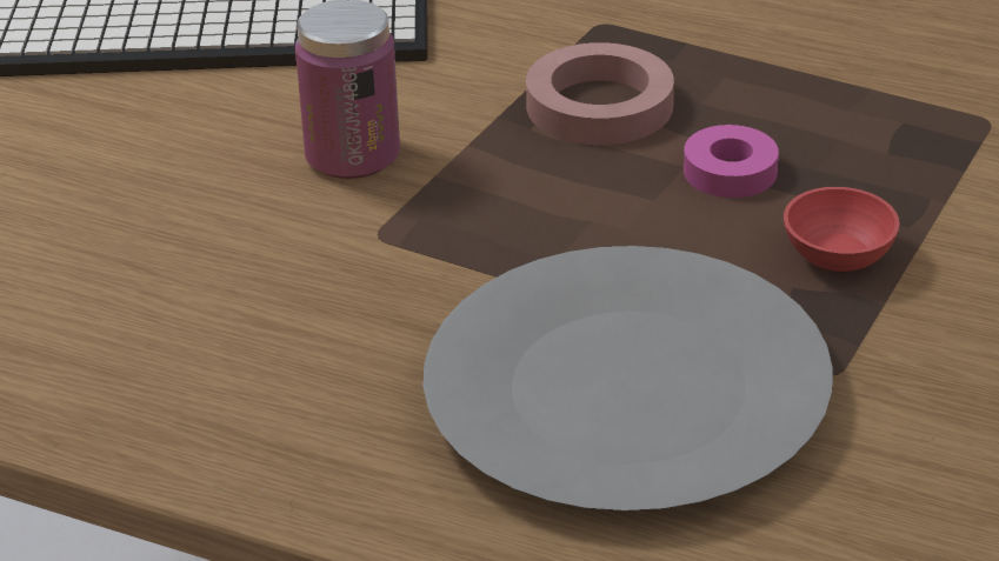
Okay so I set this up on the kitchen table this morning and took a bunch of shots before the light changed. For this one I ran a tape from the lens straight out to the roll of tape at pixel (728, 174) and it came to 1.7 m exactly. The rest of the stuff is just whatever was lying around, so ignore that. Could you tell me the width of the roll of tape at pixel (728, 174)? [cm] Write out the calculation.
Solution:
Depth ≈ 170.0 cm (given)
Edge pixels: (684, 161), (777, 161)
Size in the image = 777 − 684 = 93 px
Focal length ≈ 1880 px
Real size = depth × size in the image ÷ focal length = 170.0 × 93 ÷ 1880 = 8.4 cm
